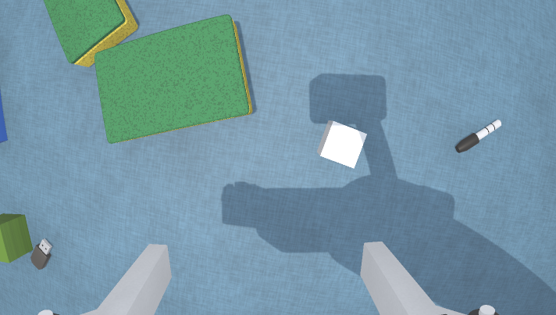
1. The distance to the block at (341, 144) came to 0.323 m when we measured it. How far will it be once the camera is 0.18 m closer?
0.143 m
